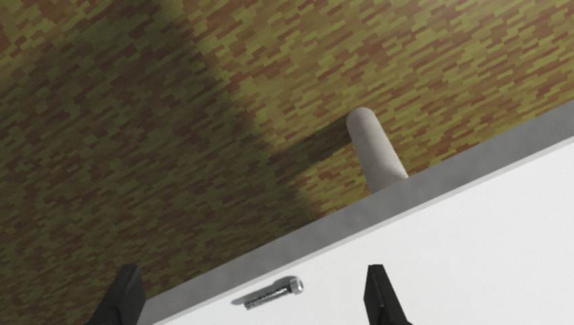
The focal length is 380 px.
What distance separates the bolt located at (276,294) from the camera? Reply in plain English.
It's roughly 0.221 m from the lens.

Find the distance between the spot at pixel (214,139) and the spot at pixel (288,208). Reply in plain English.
The distance is about 0.355 m.

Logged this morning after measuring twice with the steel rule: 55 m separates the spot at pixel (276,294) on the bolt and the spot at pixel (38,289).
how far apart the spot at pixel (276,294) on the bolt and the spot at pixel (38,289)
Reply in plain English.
It looks closer to 1.669 m, so I'd double-check that 55 m.

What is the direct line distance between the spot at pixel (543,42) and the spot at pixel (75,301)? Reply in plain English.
approx 1.879 m

